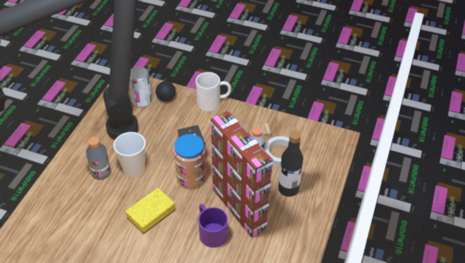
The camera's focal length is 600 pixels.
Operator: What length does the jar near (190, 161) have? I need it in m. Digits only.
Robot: 0.16
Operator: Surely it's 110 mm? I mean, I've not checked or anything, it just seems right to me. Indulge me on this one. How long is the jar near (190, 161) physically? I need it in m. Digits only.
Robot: 0.16
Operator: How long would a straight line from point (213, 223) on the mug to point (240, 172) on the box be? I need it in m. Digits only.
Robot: 0.23
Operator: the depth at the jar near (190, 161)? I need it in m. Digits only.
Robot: 1.62
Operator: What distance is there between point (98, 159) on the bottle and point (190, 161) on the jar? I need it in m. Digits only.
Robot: 0.26
